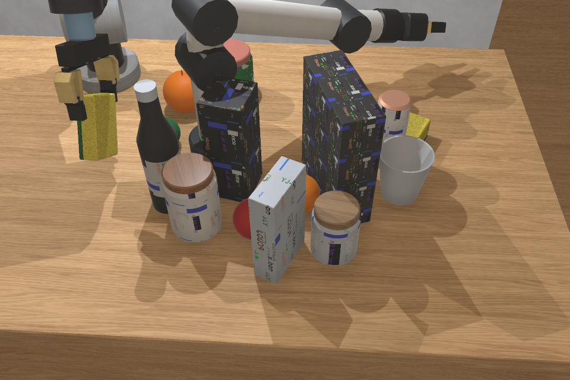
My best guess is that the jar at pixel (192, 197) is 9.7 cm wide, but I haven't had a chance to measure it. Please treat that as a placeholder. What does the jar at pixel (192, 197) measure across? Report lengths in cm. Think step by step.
Distance ~ 82.2 cm
Edge pixels: (165, 202), (218, 192)
Size in the image = sqrt((218 - 165)**2 + (202 - 192)**2) = 54 px
Focal length ~ 570 px
Actual size = distance * size in the image / focal length = 82.2 * 54 / 570 = 7.8 cm
